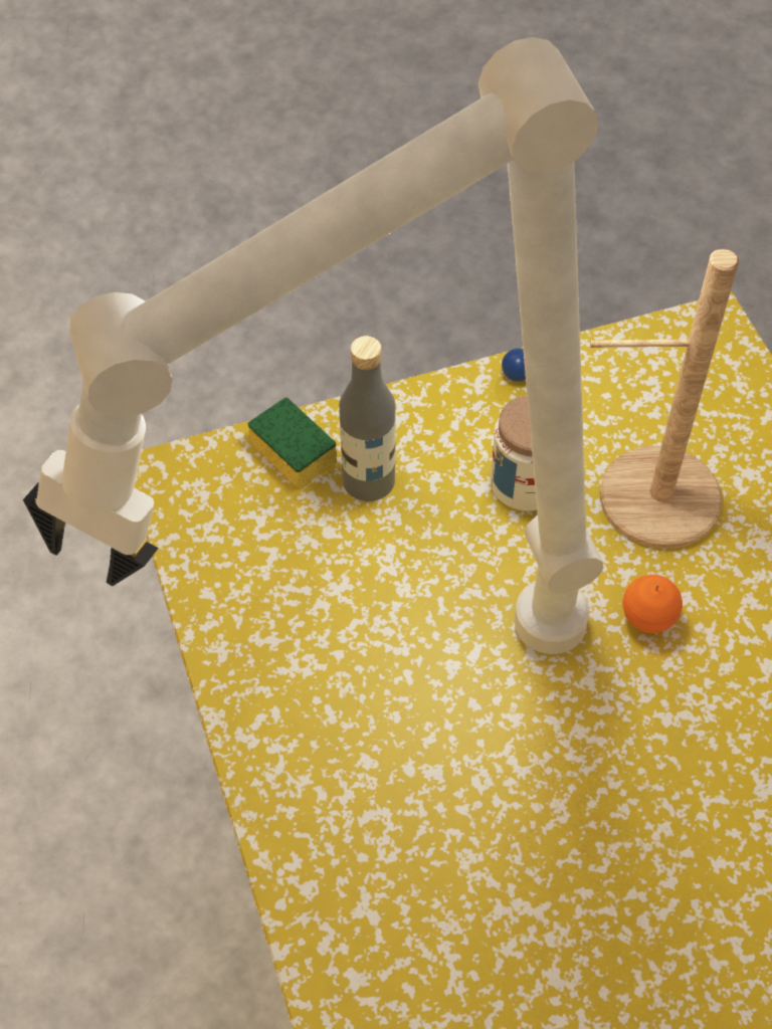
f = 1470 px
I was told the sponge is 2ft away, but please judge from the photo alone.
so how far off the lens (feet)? 5
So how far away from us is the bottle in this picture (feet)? 5
